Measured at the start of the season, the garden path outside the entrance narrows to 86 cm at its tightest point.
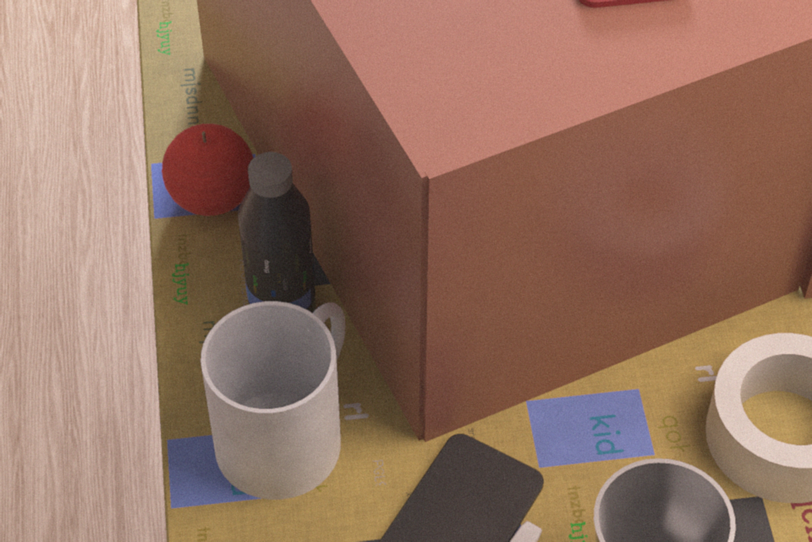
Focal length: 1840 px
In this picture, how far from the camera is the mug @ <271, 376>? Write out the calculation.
Real size ≈ 14.1 cm
Edge pixels: (270, 499), (273, 301)
Apparent size = √((273 - 270)² + (499 - 301)²) = 198 px
Distance = focal length · real size / apparent size = 1840 · 14.1 / 198 = 131.0 cm
